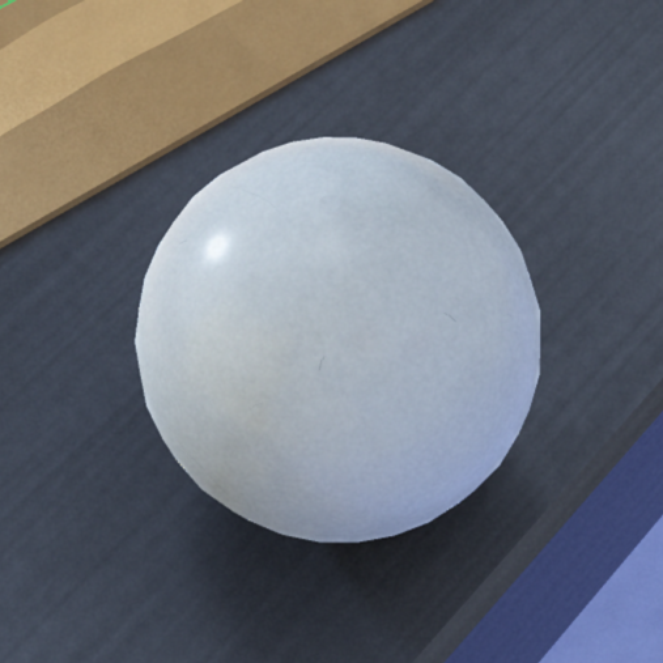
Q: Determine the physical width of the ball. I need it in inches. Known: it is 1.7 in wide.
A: 1.7 in wide.
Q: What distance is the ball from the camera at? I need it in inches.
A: It's 9.1 in away.
